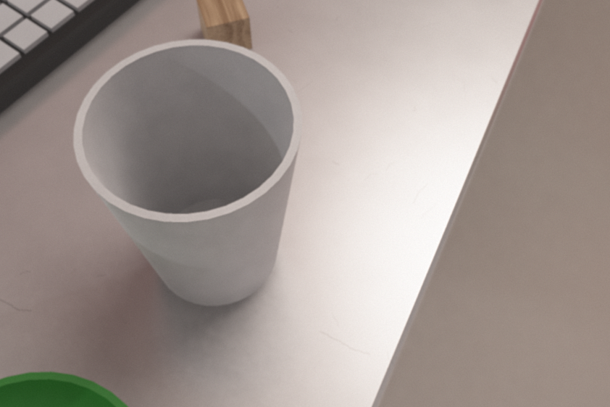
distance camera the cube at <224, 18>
0.386 m
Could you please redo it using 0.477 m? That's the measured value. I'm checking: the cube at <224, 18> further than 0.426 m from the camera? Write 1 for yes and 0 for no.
1
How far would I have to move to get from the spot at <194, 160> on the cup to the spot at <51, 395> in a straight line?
0.14 m
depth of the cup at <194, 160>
0.406 m
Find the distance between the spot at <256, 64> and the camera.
0.342 m
